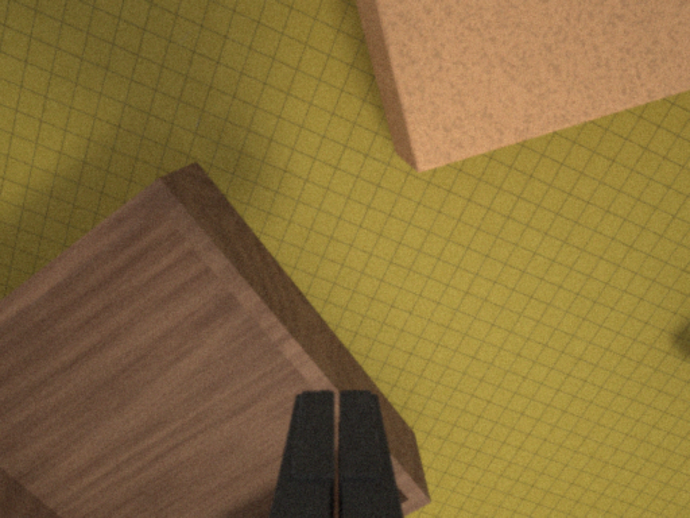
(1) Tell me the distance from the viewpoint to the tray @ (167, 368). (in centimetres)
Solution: Approx. 24.3 centimeters.
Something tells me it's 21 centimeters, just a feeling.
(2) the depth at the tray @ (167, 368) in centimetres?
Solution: Approx. 24.3 centimeters.
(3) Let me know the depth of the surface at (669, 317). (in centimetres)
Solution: Approx. 24.3 centimeters.
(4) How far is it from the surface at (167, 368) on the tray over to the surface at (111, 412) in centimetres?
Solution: Approx. 4.3 centimeters.
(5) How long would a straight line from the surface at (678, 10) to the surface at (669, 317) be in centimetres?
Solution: Approx. 16.4 centimeters.
